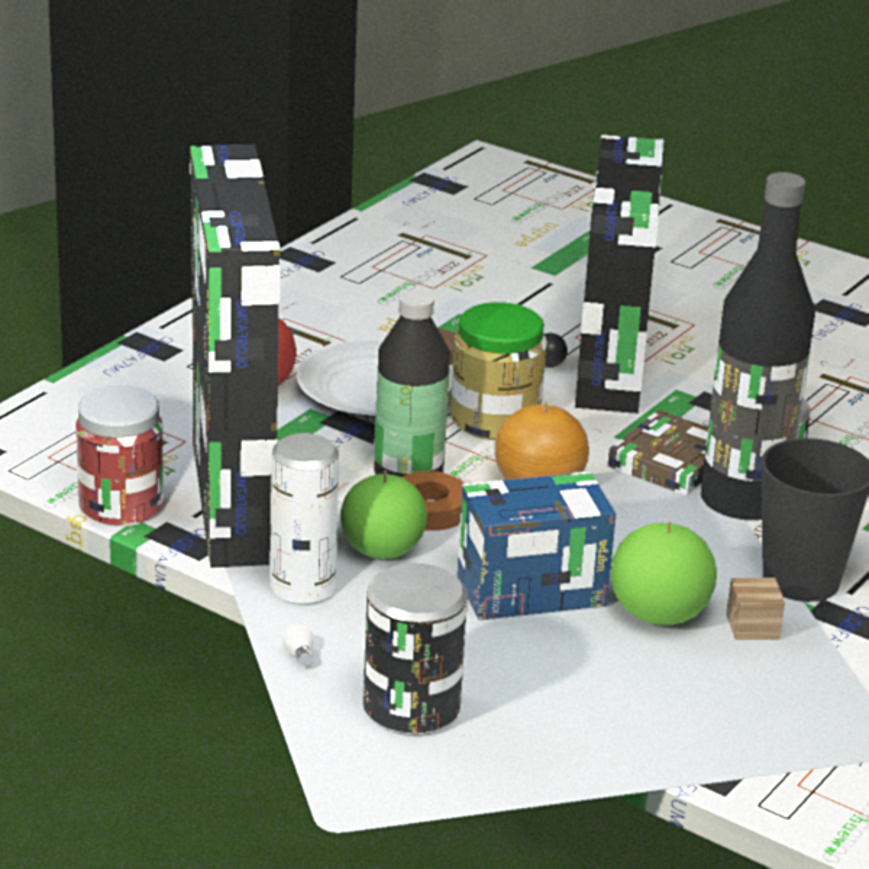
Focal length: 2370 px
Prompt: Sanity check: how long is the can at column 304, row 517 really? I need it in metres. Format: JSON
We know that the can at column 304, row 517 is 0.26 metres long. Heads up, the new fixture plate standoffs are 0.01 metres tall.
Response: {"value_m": 0.26}

